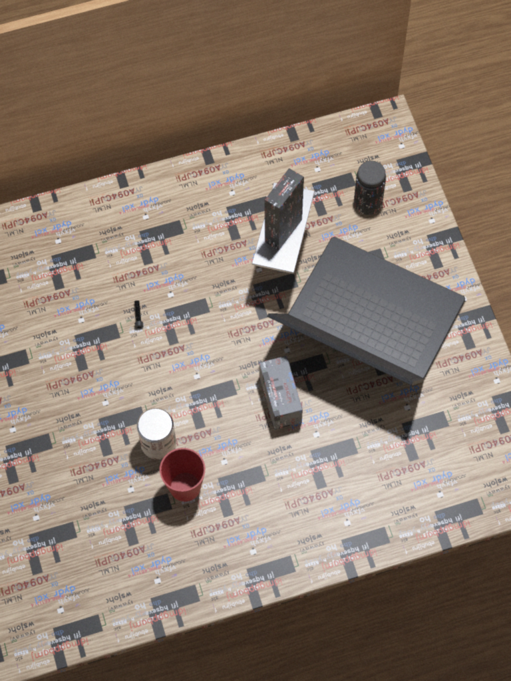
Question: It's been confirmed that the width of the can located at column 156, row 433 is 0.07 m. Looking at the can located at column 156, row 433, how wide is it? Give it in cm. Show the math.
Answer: Actual size = 7.0 cm, as given
No estimate is needed, so the answer is 7.0 cm.
